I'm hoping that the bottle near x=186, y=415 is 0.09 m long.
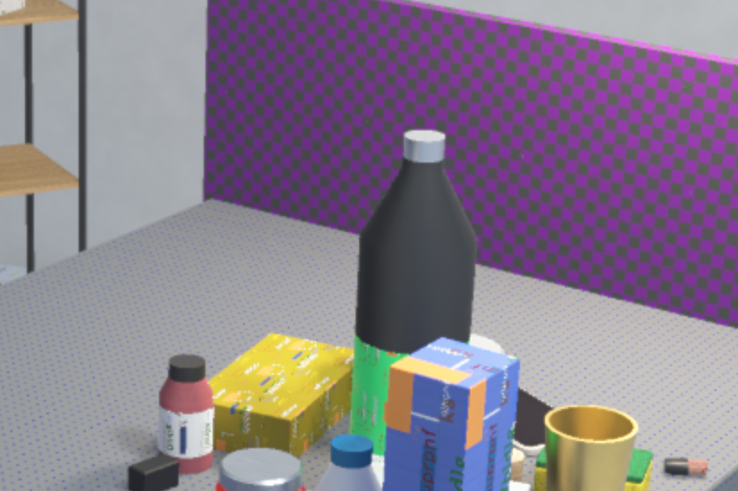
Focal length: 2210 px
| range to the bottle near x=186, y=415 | 1.78 m |
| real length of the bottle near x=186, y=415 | 0.1 m |
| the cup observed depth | 1.66 m |
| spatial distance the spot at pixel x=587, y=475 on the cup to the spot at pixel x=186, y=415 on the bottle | 0.33 m |
